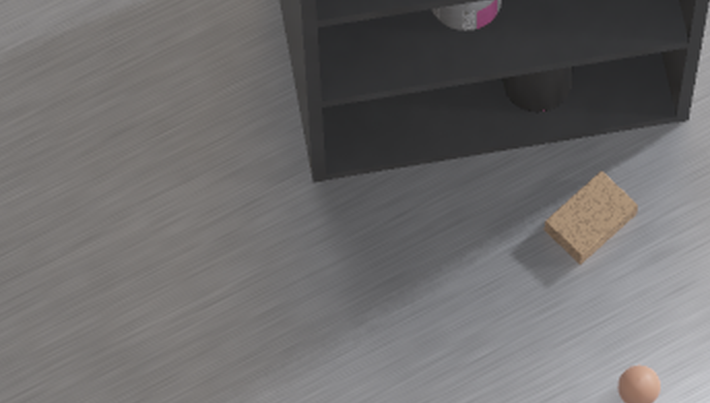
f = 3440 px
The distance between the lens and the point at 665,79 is 3.32 metres.
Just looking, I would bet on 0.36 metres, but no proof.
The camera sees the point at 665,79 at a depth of 3.32 metres.
